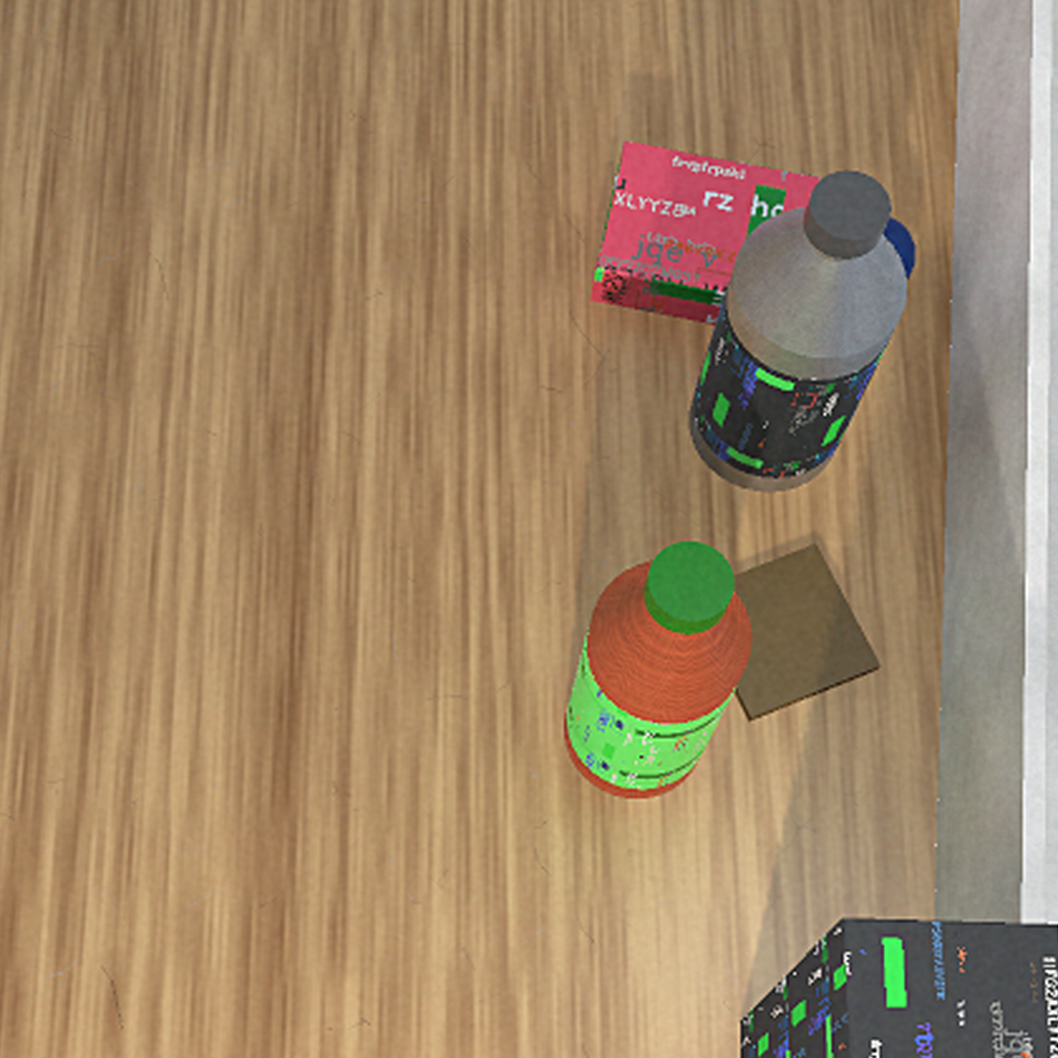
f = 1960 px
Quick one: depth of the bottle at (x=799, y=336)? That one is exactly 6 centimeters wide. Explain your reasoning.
Actual span = 6.0 cm (your figure)
Edges: (724, 304), (879, 356)
Apparent span = √((879 - 724)² + (356 - 304)²) = 163 px
Depth = focal length · actual span / apparent span = 1960 · 6.0 / 163 = 72.1 cm
